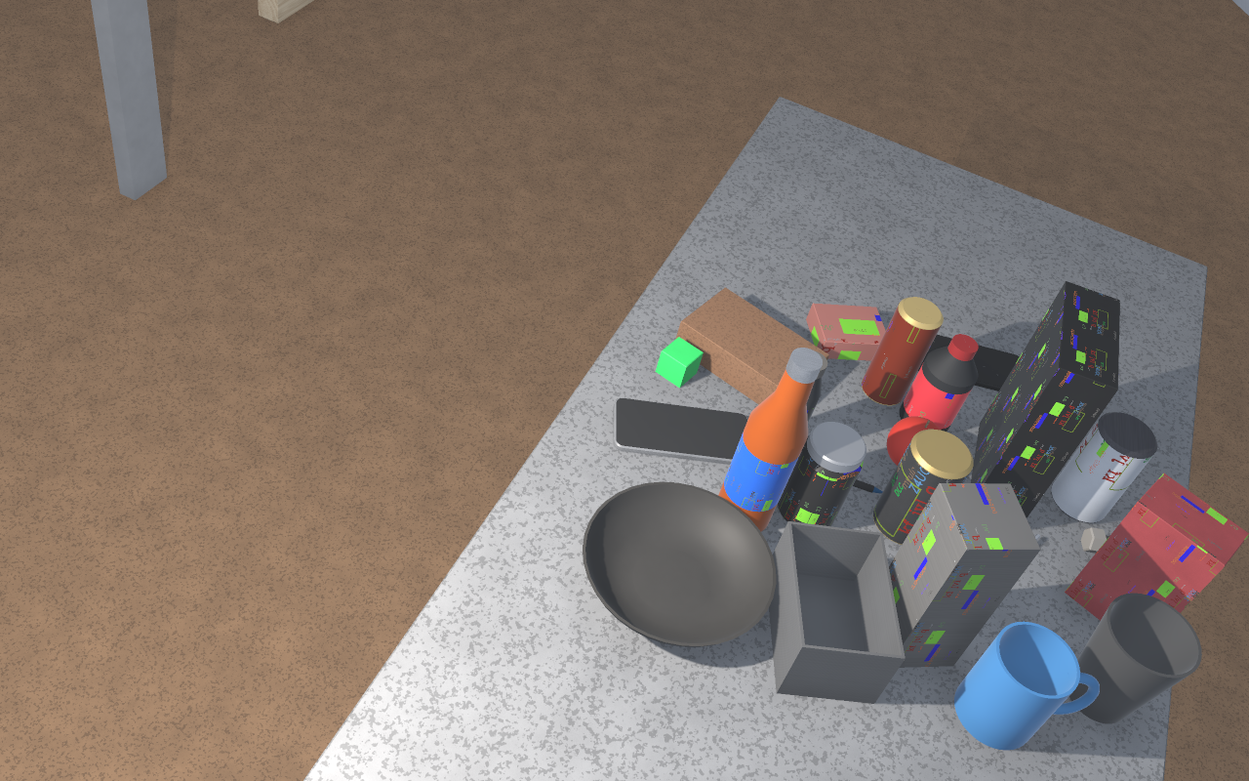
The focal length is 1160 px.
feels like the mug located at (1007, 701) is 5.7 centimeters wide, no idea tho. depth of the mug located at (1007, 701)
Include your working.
Actual size ≈ 7.9 cm
Endpoints: (986, 649), (1044, 720)
Apparent size = √((1044 − 986)² + (720 − 649)²) = 92 px
Depth = focal length × actual size ÷ apparent size = 1160 × 7.9 ÷ 92 = 99.6 cm
